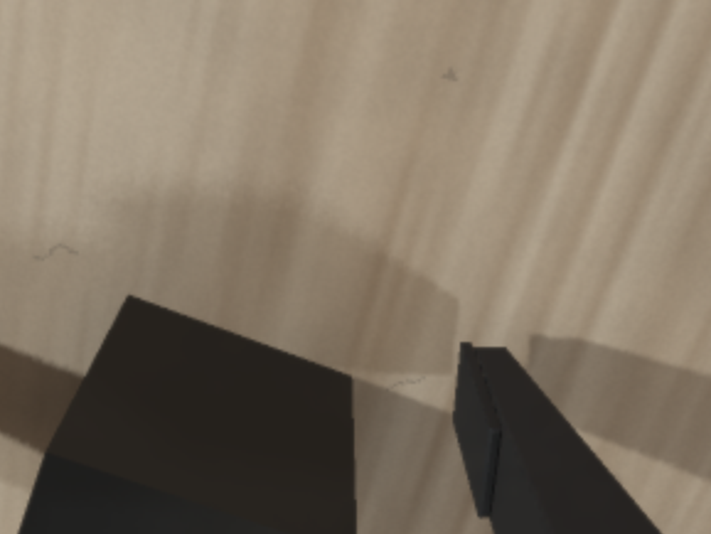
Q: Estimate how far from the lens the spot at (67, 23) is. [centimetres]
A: 11.1 centimeters
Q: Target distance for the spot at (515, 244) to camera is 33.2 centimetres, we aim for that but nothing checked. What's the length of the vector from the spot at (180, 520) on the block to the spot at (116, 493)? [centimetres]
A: 0.9 centimeters
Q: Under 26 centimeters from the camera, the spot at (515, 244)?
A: Yes
